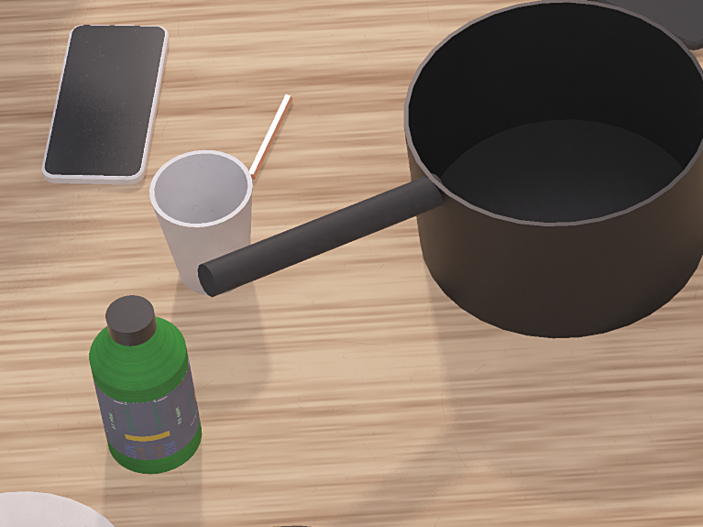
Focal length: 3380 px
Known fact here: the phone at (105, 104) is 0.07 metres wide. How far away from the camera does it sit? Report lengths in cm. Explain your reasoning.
Real size = 7.0 cm (given)
Edge pixels: (56, 95), (155, 113)
Size in the image = sqrt((155 - 56)**2 + (113 - 95)**2) = 101 px
Depth = focal length * real size / size in the image = 3380 * 7.0 / 101 = 234.3 cm
